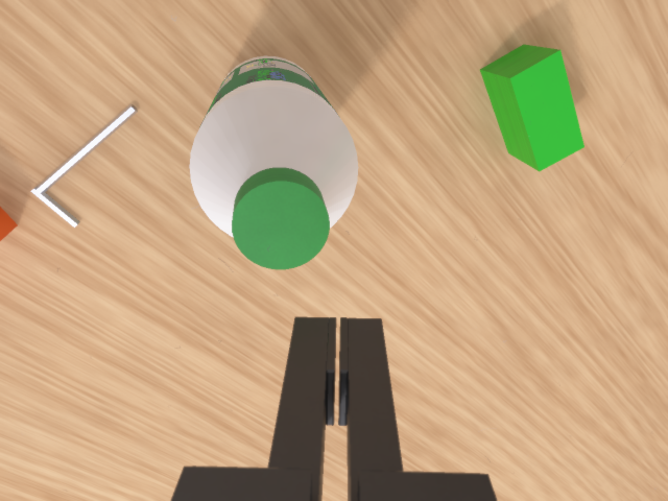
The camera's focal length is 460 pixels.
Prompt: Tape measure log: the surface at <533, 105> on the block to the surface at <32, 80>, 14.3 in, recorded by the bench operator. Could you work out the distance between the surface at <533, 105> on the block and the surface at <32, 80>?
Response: 14.3 in.

